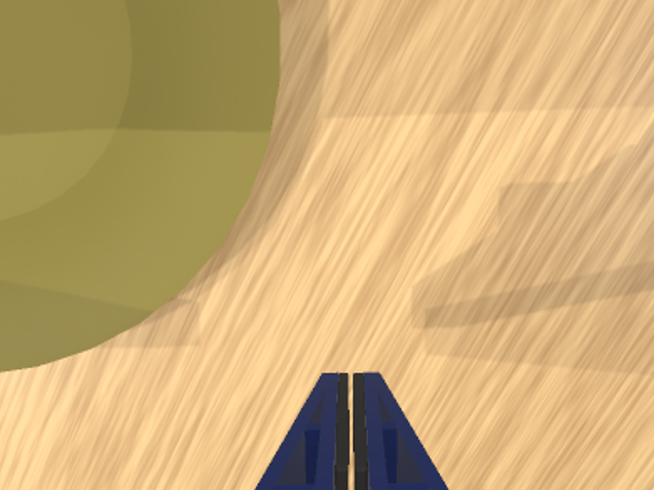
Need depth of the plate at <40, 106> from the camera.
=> About 6.5 inches from the camera.
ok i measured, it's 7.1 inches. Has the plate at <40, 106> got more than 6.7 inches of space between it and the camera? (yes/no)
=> yes
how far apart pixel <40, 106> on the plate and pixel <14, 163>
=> 0.7 inches
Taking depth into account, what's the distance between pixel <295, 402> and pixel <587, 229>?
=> I get 4.2 inches.
